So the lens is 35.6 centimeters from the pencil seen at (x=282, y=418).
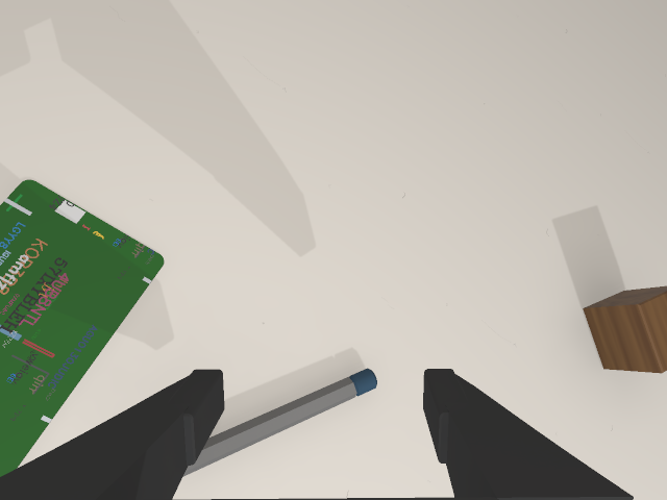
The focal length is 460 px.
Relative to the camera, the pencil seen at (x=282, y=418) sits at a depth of 35.6 centimeters.
